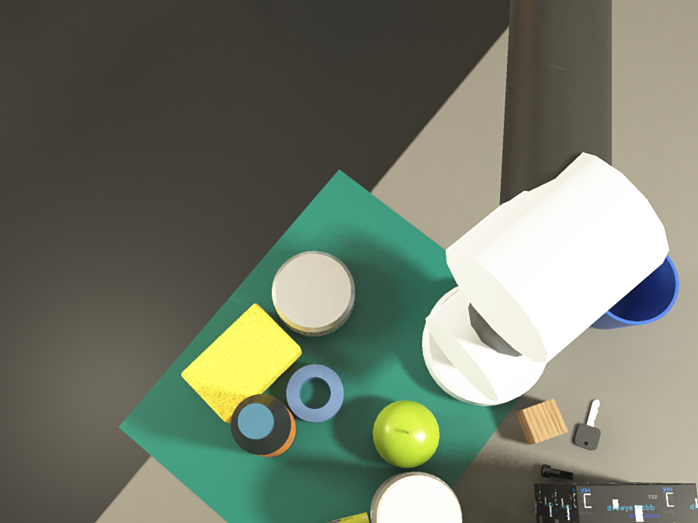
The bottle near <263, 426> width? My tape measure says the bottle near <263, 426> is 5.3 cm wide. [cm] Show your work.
Physical span = 5.3 cm (your figure)
Answer: 5.3 cm
